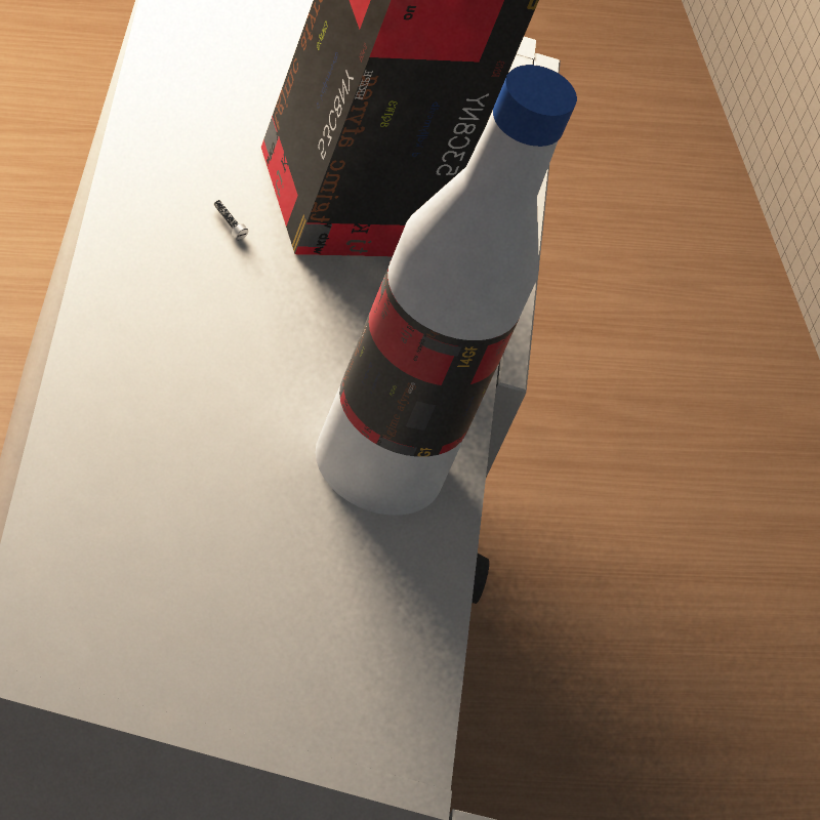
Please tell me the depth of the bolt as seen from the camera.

~5.1 feet

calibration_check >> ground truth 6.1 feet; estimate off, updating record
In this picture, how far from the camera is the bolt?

6.1 feet

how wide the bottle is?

~0.2 feet

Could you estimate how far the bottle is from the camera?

~5.4 feet

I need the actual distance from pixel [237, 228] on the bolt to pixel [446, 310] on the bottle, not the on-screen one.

~0.8 feet

